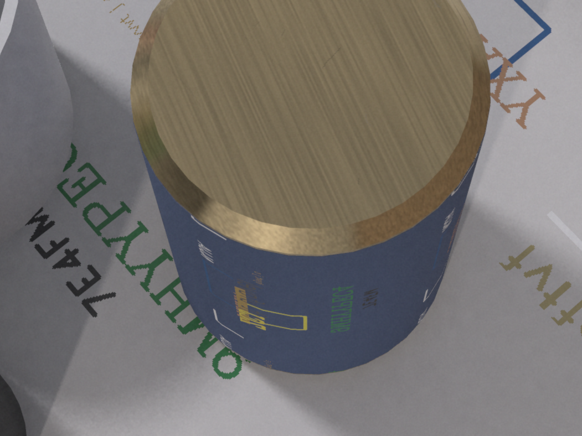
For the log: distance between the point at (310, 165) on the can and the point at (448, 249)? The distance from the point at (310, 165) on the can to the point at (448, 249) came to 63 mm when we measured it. 63 mm
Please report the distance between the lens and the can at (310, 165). Depth: 255 mm.
